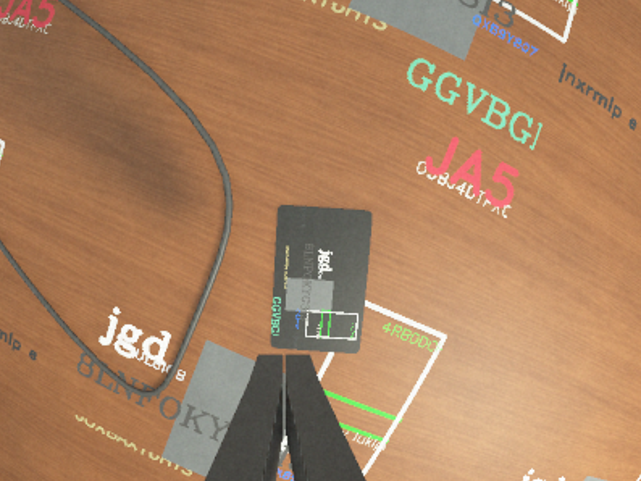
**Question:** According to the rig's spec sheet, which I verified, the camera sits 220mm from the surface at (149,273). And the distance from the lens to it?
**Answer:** 220mm

